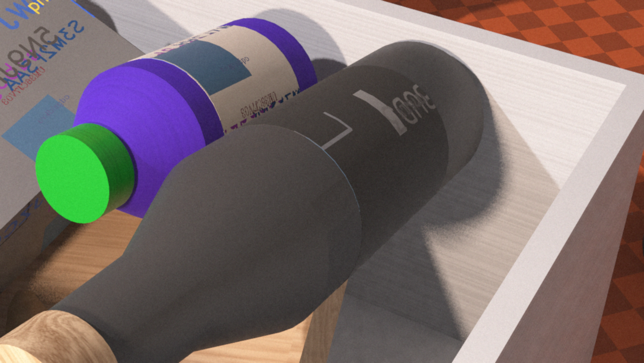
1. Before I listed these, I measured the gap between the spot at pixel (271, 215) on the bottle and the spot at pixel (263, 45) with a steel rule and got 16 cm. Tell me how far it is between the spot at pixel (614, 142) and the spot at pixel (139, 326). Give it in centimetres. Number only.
23.1
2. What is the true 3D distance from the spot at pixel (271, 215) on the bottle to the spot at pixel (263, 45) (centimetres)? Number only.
16
